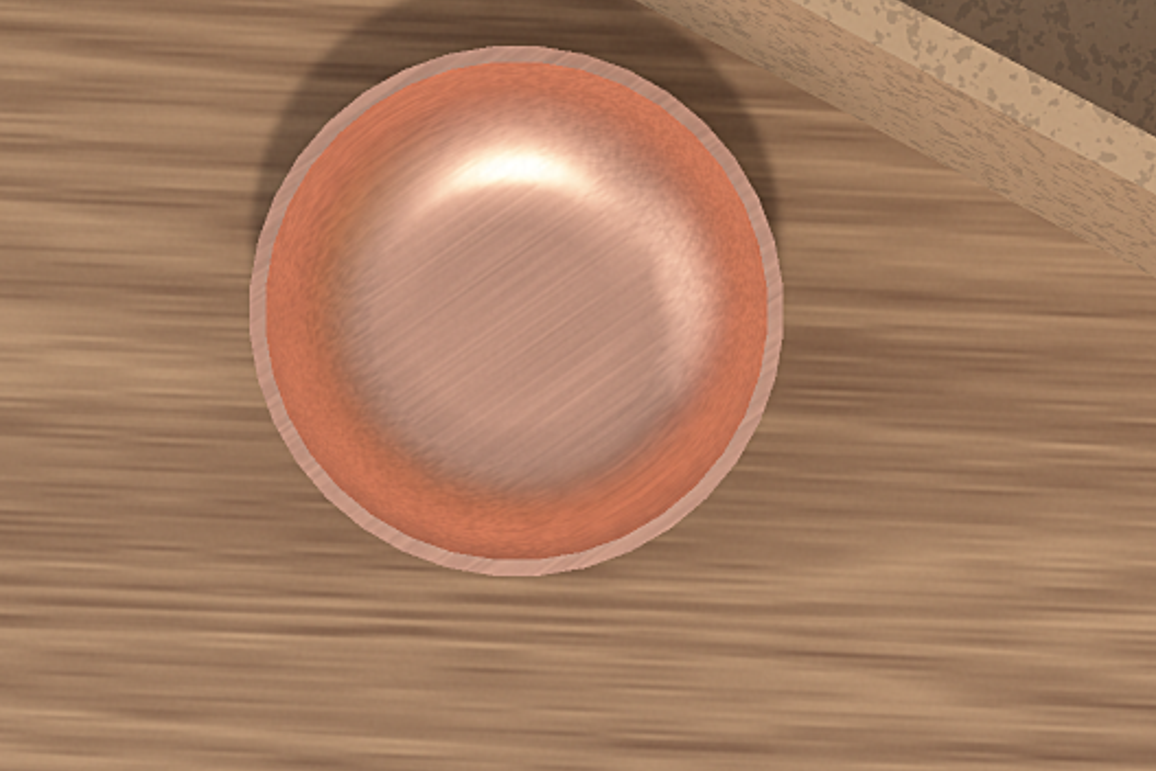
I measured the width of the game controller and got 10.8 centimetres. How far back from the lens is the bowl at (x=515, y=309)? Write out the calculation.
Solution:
Physical size ~ 10.0 cm
Edge pixels: (250, 311), (782, 311)
Apparent size = 782 - 250 = 532 px
Focal length ~ 5900 px
Distance = focal length * physical size / apparent size = 5900 * 10.0 / 532 = 110.9 cm
